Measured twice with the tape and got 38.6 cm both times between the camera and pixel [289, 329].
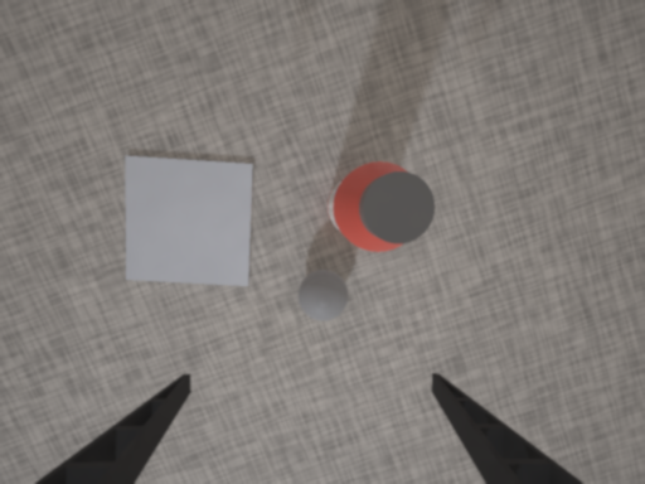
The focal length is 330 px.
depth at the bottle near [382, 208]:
18.5 cm
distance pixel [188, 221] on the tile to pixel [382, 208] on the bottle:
25.4 cm
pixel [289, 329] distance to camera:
38.6 cm
